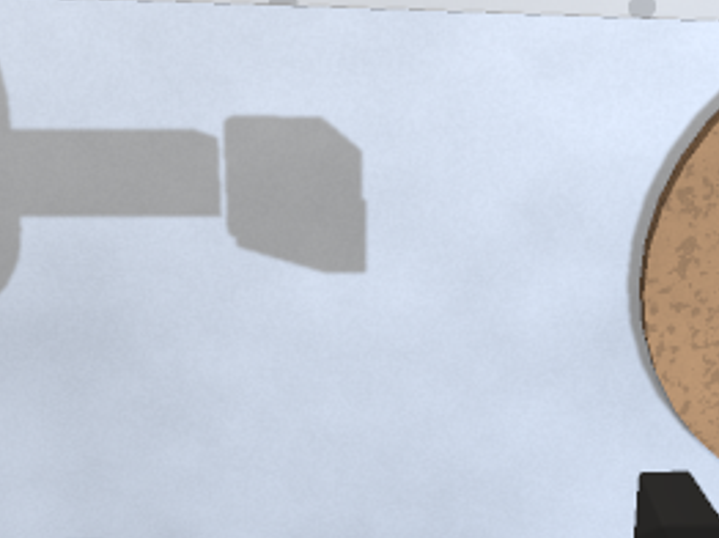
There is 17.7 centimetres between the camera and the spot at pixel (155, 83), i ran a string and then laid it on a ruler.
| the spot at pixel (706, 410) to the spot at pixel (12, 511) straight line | 12.5 centimetres |
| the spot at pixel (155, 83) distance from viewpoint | 17.7 centimetres |
